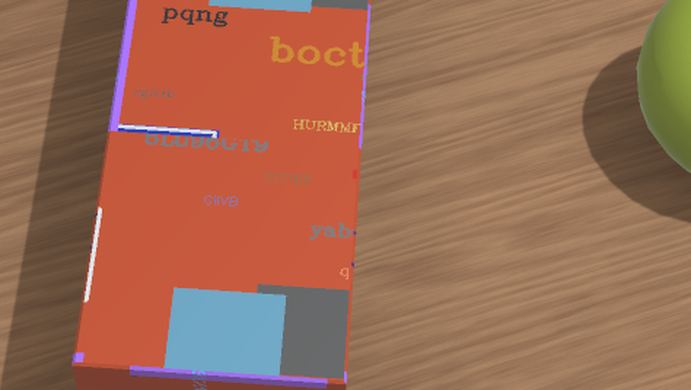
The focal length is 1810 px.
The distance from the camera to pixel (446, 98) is 61.4 cm.
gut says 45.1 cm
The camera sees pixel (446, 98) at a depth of 61.4 cm.
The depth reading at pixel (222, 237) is 50.5 cm.
